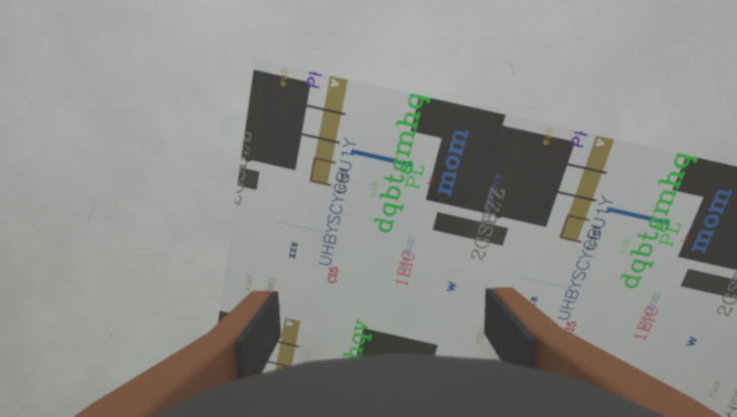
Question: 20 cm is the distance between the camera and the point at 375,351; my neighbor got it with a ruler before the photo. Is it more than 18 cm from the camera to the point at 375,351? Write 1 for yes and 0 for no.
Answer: 1

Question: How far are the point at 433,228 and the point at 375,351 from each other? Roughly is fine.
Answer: about 8 cm

